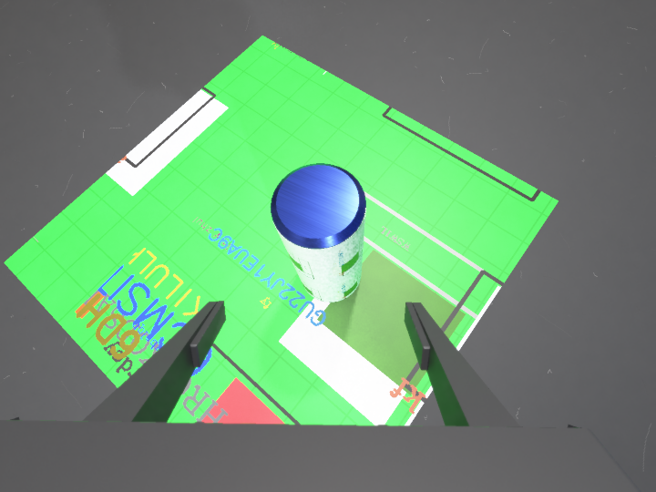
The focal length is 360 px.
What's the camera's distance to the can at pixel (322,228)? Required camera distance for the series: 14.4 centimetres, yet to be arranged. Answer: 18.9 centimetres
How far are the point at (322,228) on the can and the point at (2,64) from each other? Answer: 52.2 centimetres
